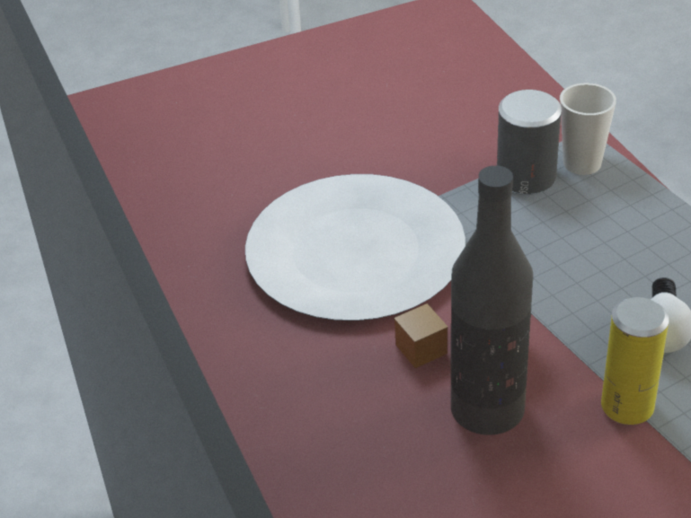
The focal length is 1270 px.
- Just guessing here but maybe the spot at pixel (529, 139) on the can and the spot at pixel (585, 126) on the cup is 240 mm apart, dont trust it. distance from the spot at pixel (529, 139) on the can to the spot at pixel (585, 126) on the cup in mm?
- approximately 77 mm
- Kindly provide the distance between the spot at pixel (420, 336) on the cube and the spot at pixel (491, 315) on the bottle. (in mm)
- approximately 174 mm
